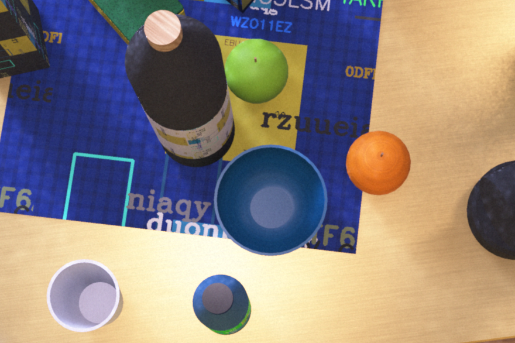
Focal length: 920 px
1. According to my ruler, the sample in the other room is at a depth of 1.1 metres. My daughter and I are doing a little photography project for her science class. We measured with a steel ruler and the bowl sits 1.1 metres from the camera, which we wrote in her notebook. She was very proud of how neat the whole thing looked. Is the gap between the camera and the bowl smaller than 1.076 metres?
no
